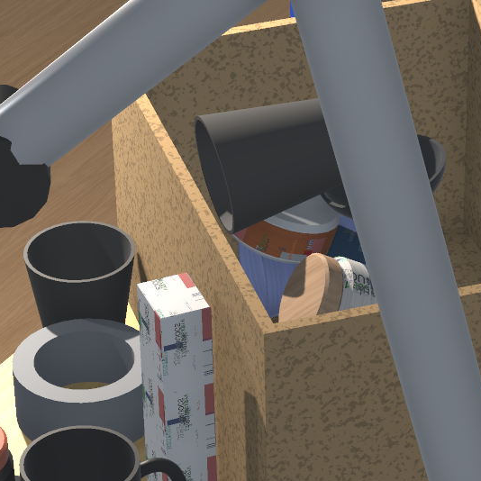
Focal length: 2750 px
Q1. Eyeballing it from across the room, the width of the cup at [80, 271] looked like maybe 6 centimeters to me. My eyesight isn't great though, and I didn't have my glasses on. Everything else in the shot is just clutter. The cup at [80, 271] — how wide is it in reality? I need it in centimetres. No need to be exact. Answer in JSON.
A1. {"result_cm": 8}

